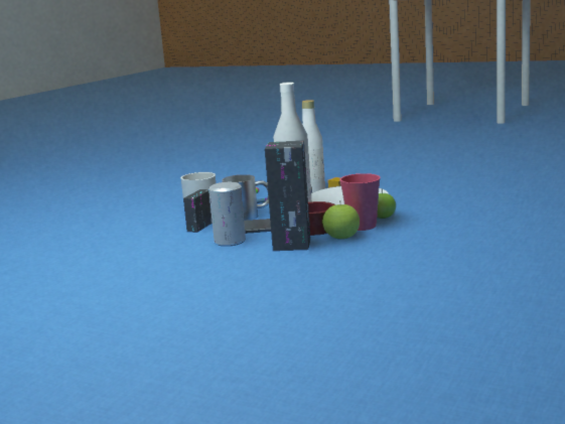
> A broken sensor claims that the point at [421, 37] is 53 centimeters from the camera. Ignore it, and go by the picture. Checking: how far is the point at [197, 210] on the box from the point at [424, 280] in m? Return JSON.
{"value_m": 0.58}
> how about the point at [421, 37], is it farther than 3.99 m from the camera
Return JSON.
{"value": true}
